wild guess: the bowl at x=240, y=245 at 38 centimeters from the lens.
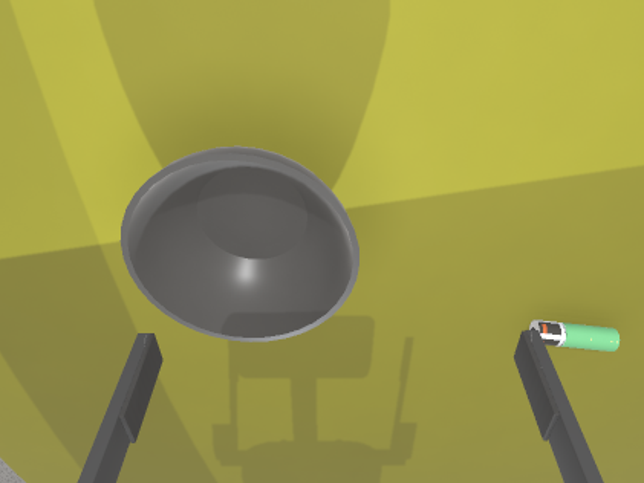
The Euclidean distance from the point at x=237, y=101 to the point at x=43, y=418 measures 29.1 centimeters.
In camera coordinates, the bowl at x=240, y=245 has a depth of 27 centimeters.
